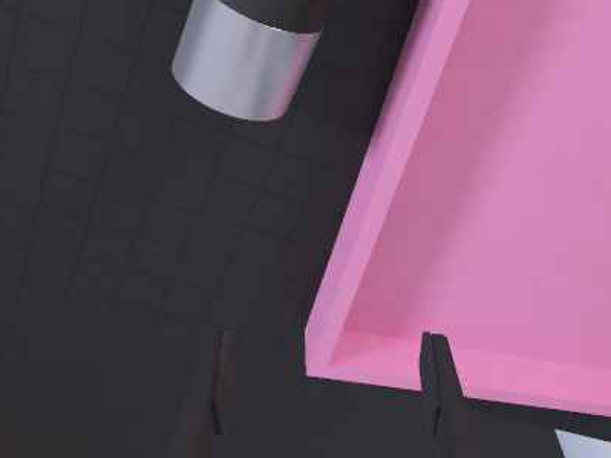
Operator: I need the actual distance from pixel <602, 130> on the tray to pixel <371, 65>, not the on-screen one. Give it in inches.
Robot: 3.1 inches
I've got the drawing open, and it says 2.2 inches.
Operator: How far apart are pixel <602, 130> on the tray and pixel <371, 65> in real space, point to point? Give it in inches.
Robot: 2.2 inches
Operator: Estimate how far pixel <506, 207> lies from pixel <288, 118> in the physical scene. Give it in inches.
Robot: 2.3 inches
